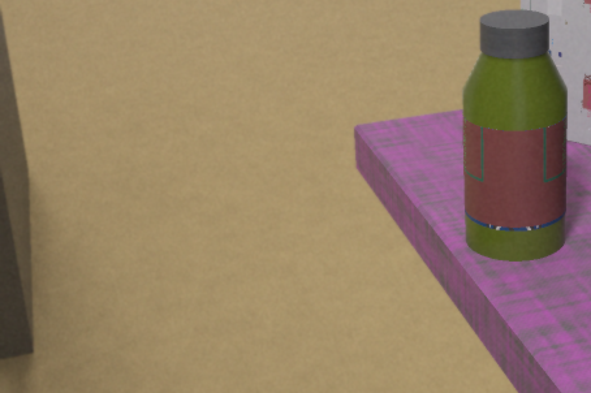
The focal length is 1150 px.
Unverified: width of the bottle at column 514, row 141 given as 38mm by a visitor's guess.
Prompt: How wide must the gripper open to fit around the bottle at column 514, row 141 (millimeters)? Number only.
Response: 45

